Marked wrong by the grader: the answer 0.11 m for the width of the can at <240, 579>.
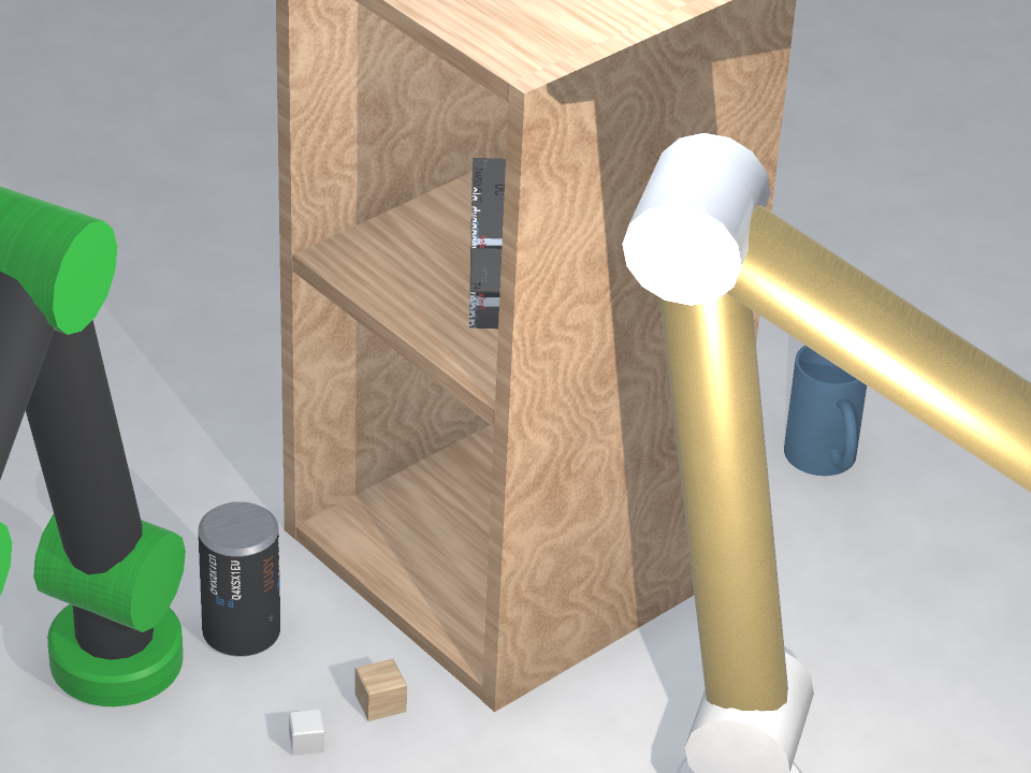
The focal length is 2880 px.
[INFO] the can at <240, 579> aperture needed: 0.06 m
